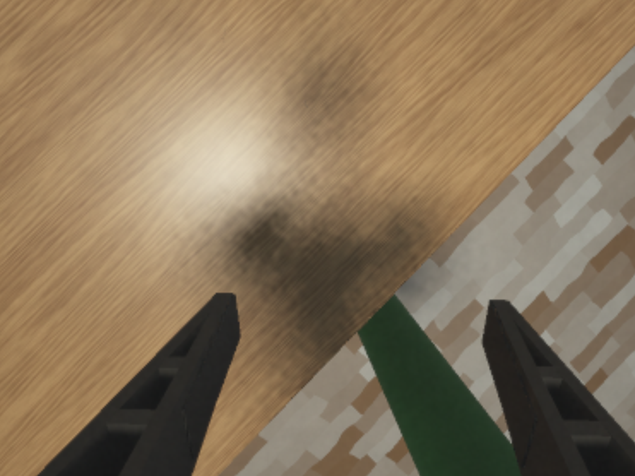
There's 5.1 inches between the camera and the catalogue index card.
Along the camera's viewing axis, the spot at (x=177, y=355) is 4.3 inches out.
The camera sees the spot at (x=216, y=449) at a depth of 11.9 inches.
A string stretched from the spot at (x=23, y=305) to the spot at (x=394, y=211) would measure 8.5 inches.
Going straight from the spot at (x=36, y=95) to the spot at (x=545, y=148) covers 41 inches.
